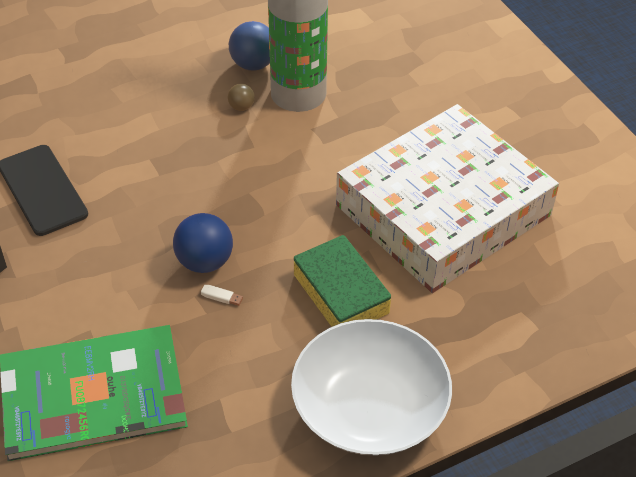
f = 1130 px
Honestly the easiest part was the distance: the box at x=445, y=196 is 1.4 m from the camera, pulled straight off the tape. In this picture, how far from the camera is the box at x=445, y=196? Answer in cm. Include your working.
Distance = 140.0 cm, as given
There's nothing to calculate: the depth is 140.0 cm.
